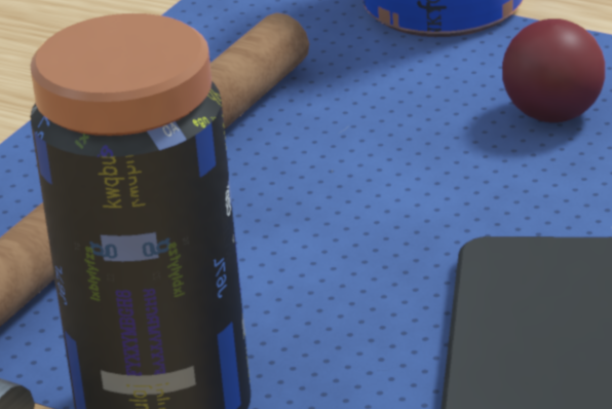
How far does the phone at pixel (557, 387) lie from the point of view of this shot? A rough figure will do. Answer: 77 cm
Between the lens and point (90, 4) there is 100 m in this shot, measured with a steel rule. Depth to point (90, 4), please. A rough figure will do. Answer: I think there's been a mix-up: it looks like 105 cm, not 100 m.
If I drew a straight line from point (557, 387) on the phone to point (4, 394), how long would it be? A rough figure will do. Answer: 19 cm
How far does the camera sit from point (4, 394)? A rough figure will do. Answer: 76 cm
